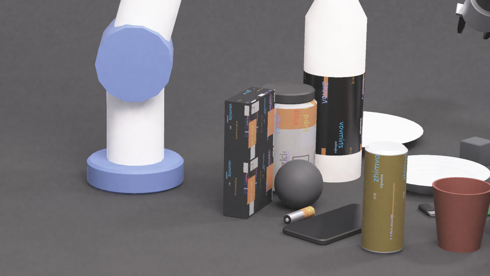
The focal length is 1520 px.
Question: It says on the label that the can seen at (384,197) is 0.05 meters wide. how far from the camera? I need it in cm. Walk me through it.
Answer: Physical size ≈ 5.0 cm (from the question)
Edge pixels: (363, 197), (405, 198)
Size in pixels = √((405 - 363)² + (198 - 197)²) = 42 px
Distance from the camera = focal length · physical size / size in pixels = 1520 · 5.0 / 42 = 181.0 cm
